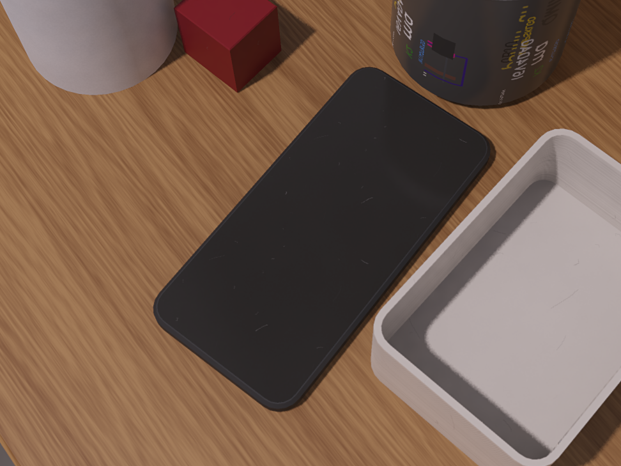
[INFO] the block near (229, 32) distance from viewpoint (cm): 43.1
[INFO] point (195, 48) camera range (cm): 45.5
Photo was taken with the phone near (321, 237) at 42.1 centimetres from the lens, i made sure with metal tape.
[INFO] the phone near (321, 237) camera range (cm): 42.1
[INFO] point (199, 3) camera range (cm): 43.7
